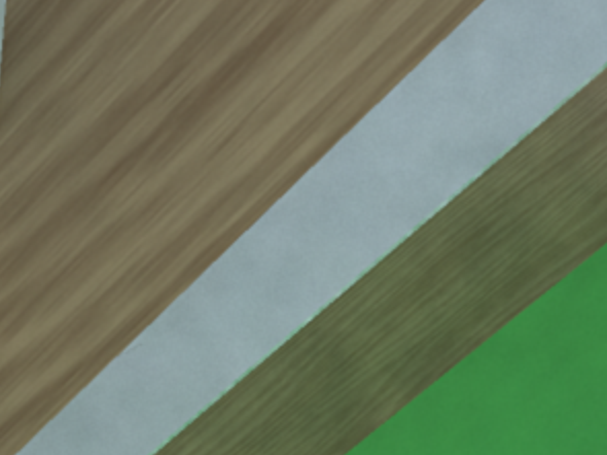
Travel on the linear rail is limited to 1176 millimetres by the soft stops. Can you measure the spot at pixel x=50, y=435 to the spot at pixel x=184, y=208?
about 100 millimetres
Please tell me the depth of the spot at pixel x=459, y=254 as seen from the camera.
about 997 millimetres
